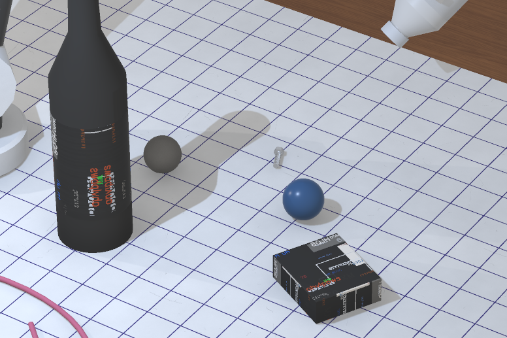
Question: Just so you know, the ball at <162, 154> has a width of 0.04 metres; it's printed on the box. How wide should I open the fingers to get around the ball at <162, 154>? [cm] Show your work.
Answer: Real span ~ 4.0 cm (as stated)
No estimate is needed, so the answer is 4.0 cm.
